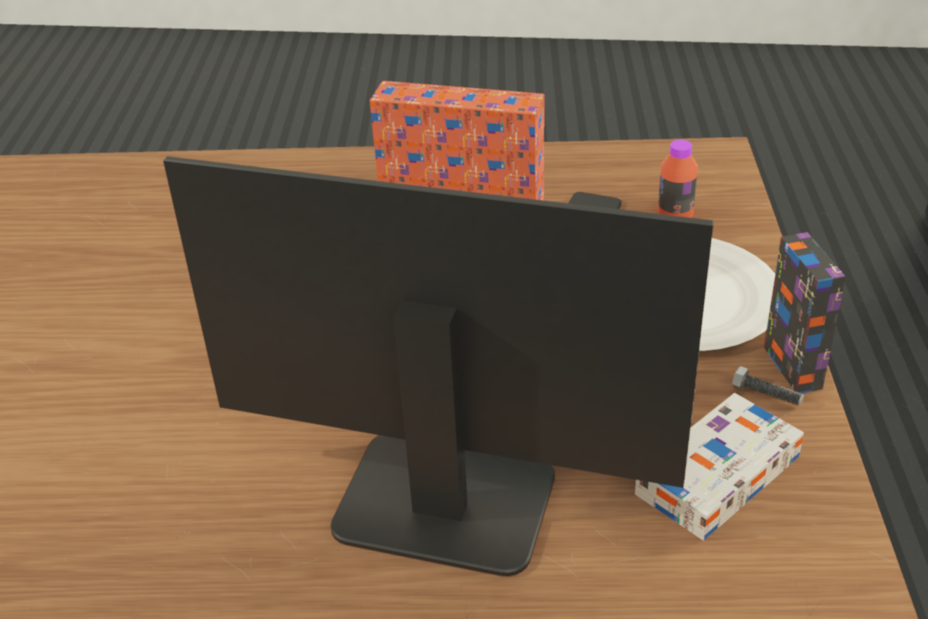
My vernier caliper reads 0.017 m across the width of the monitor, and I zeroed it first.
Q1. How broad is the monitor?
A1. About 0.508 m, going by the photo. Is 0.017 m a typo?

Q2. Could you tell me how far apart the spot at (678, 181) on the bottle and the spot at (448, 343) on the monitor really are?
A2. 0.684 m

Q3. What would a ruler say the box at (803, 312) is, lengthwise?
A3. 0.183 m

